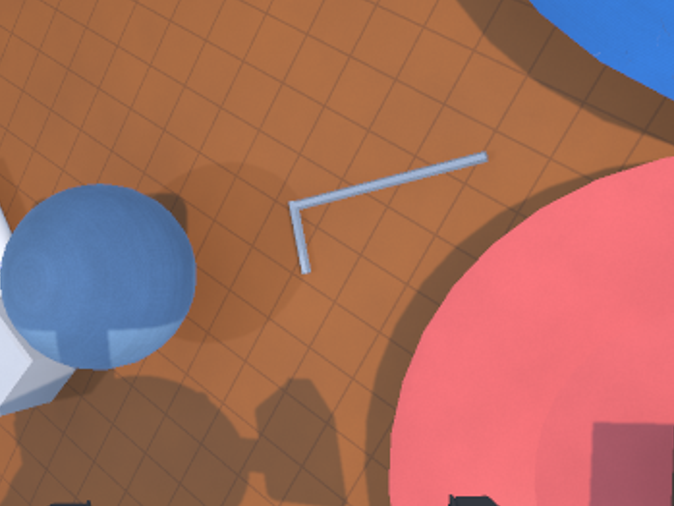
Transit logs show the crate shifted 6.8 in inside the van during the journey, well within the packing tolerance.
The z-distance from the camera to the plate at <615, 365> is 8 in.
